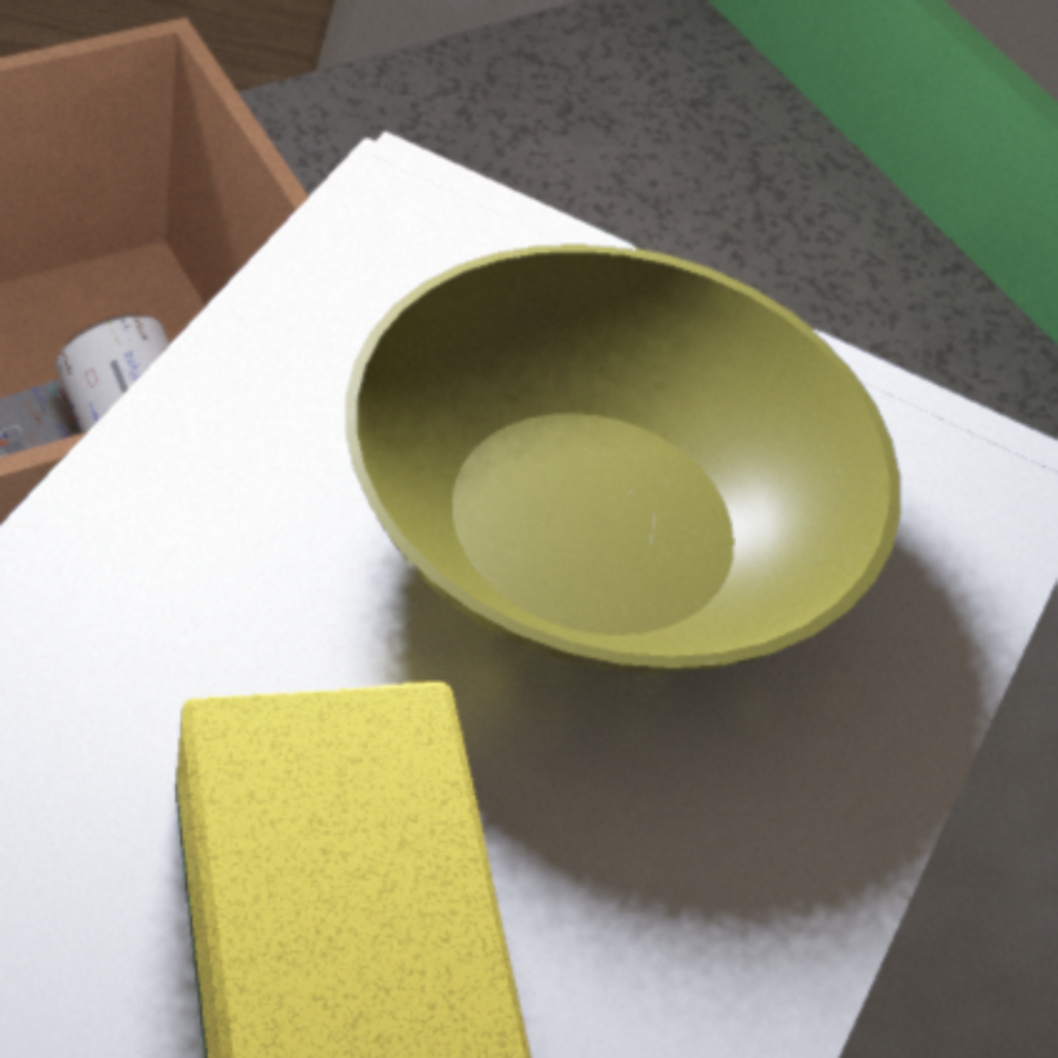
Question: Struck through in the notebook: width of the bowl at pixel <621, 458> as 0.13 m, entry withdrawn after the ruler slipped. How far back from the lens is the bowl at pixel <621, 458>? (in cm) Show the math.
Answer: Physical size ≈ 13.0 cm
Edges: (345, 390), (896, 528)
Size in pixels = √((896 - 345)² + (528 - 390)²) = 568 px
Focal length ≈ 1910 px
Depth = focal length × physical size / size in pixels = 1910 × 13.0 / 568 = 43.7 cm
